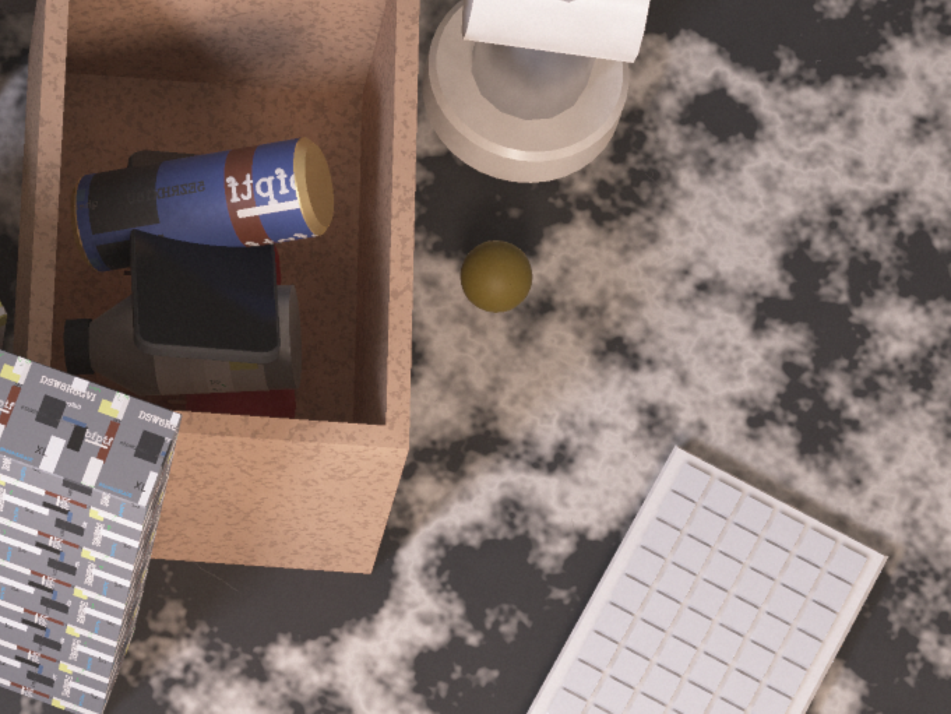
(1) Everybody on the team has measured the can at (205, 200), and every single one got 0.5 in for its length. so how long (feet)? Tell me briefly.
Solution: About 0.5 ft, going by the photo. Is 0.5 in a typo?
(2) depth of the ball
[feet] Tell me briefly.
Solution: 11.6 ft from the camera.
